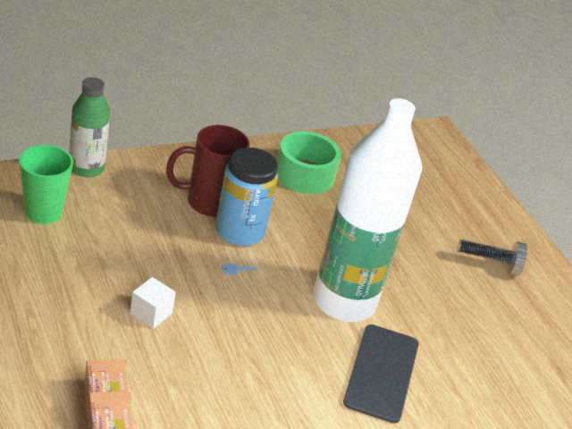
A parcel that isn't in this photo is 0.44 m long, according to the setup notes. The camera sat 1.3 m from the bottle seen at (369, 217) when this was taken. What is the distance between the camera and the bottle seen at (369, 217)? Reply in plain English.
In camera coordinates, the bottle seen at (369, 217) has a depth of 1.3 m.
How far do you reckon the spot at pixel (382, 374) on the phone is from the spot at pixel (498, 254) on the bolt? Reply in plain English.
Going straight from the spot at pixel (382, 374) on the phone to the spot at pixel (498, 254) on the bolt covers 0.3 m.
